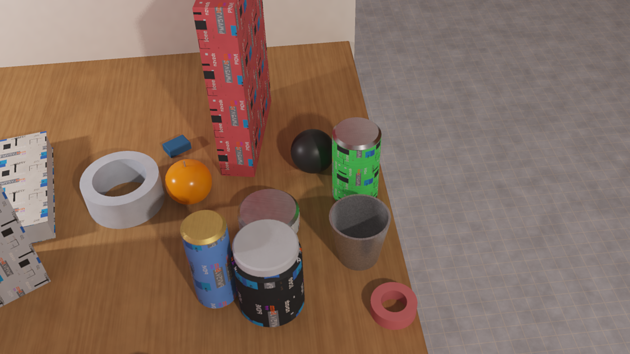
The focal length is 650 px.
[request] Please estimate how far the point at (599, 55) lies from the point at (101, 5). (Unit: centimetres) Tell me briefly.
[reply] roughly 182.4 cm
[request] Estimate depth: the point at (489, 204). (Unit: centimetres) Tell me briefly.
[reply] Roughly 182.1 cm.
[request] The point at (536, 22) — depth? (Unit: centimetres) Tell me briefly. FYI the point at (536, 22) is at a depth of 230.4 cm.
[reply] From what you told me, 230.4 cm.
